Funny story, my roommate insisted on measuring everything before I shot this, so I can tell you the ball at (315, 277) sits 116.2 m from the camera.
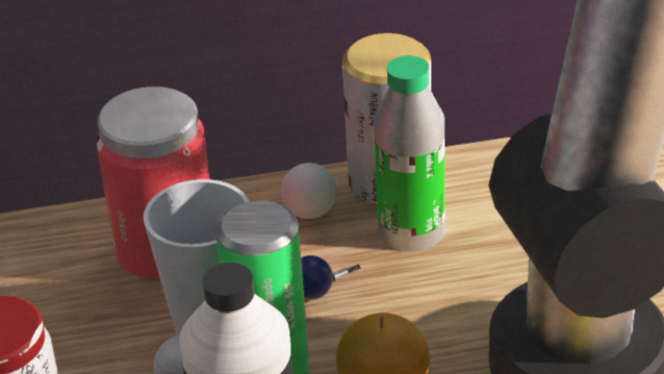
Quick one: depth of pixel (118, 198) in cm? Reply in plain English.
About 116.4 centimeters from the camera.
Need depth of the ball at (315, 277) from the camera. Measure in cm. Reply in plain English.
That 116.2 m doesn't fit this picture. I'd estimate 116.2 centimeters.
